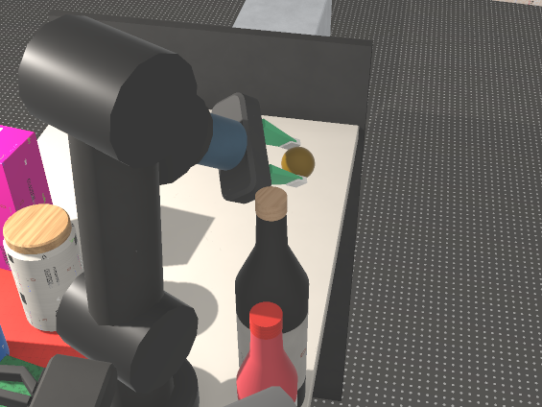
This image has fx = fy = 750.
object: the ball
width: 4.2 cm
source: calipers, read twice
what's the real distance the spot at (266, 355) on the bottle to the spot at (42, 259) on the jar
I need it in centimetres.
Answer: It comes to 34.8 cm.
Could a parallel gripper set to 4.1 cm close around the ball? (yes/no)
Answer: no
